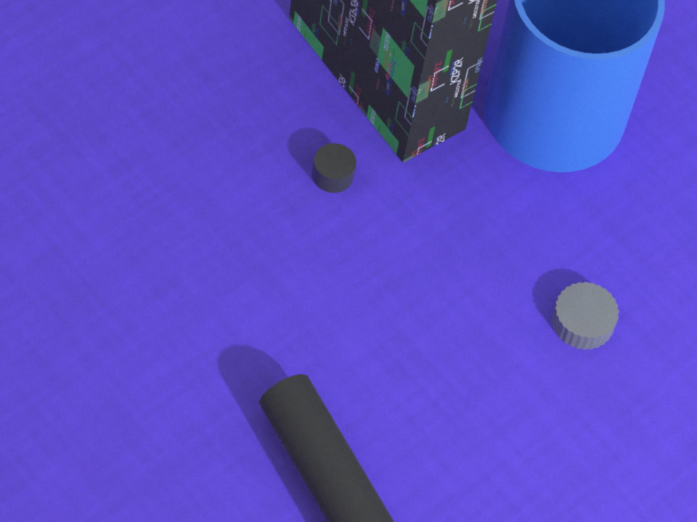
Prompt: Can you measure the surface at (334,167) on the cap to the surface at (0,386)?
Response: The 3D distance between the surface at (334,167) on the cap and the surface at (0,386) comes to 18.6 cm.

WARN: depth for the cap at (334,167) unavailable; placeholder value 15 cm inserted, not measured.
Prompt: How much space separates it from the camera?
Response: The distance between the lens and the cap at (334,167) is 117.3 cm.

